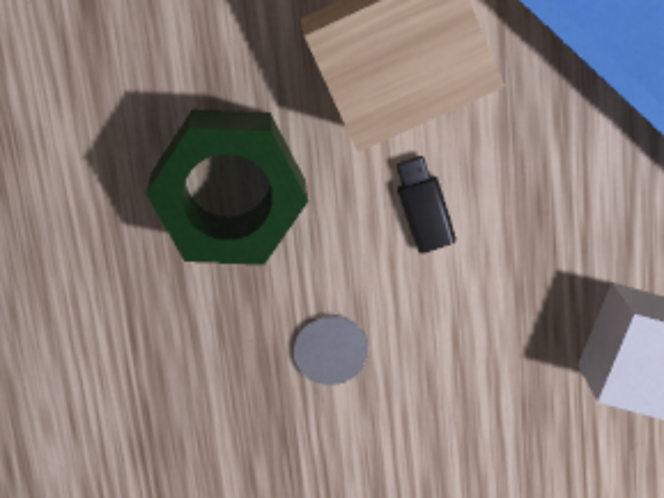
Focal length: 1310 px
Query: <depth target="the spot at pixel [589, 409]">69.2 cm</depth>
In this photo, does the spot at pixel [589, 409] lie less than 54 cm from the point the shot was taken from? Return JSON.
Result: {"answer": false}
